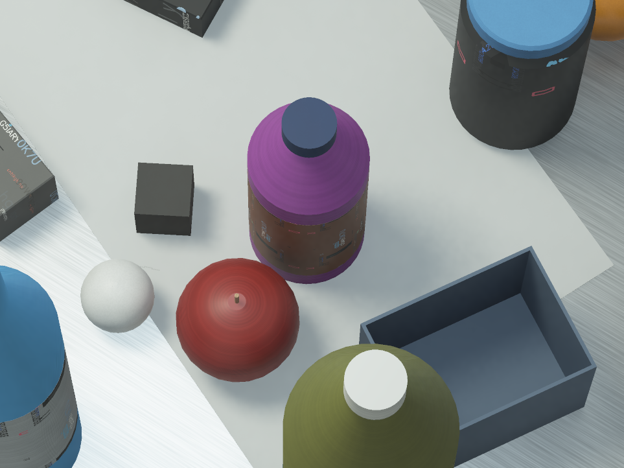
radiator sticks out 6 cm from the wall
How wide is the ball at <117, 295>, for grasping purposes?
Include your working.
Depth ≈ 175.5 cm
Edge pixels: (91, 270), (143, 321)
Apparent size = √((143 − 91)² + (321 − 270)²) = 73 px
Focal length ≈ 3060 px
Actual size = depth × apparent size / focal length = 175.5 × 73 / 3060 = 4.2 cm
